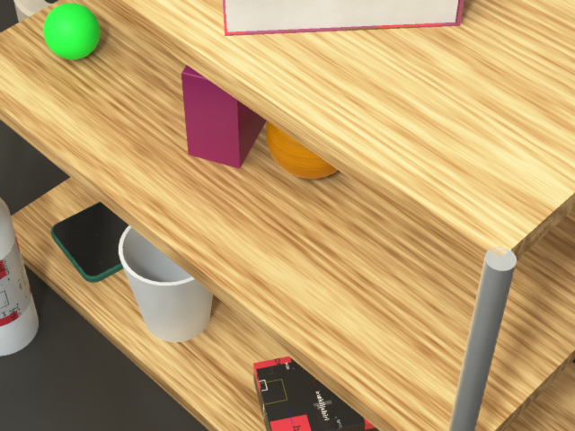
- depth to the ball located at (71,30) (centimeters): 85.4
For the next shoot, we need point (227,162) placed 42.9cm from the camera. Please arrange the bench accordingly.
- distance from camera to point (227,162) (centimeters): 80.7
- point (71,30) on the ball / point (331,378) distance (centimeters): 34.3
